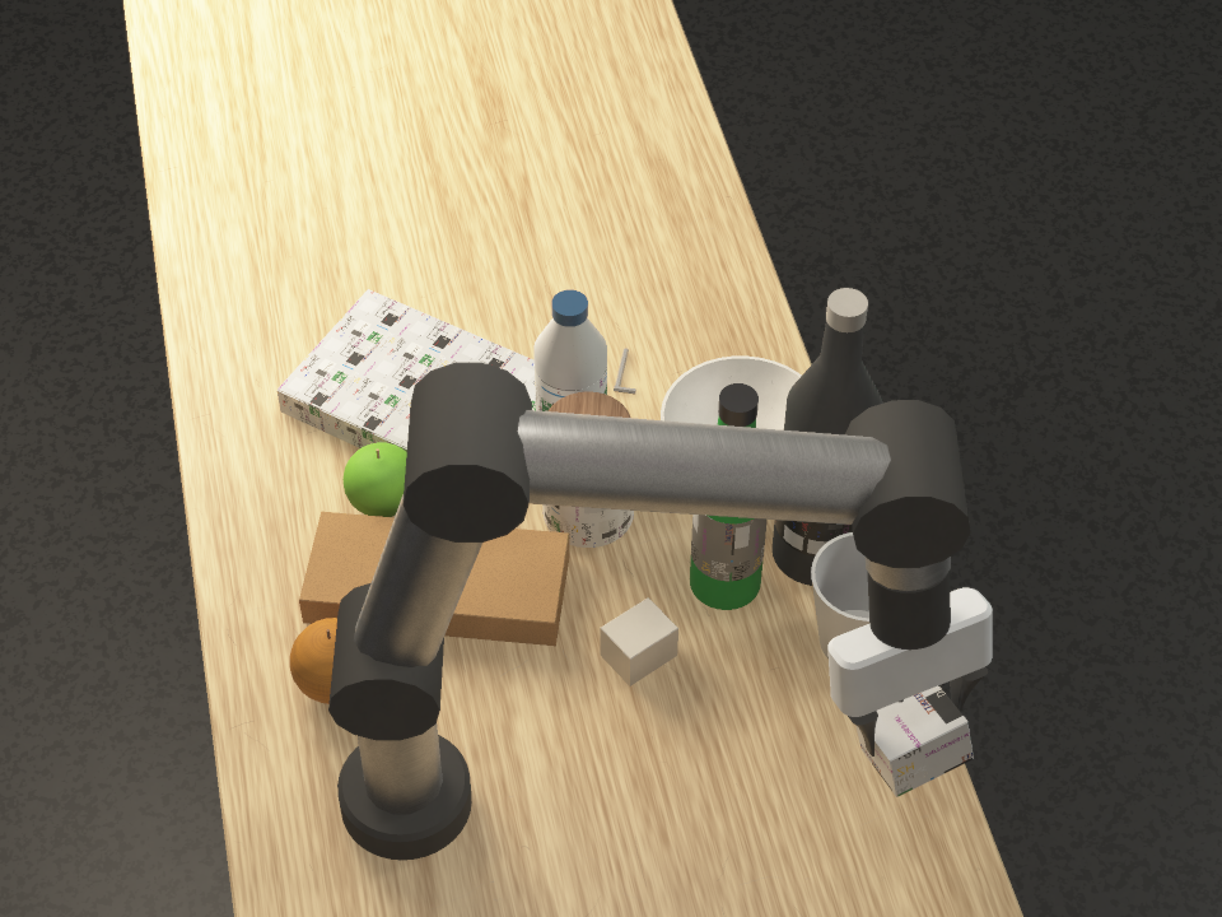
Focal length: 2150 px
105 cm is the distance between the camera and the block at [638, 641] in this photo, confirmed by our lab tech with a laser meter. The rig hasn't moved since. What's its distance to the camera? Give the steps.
Depth = 105.0 cm, as given
There's nothing to calculate: the depth is 105.0 cm.
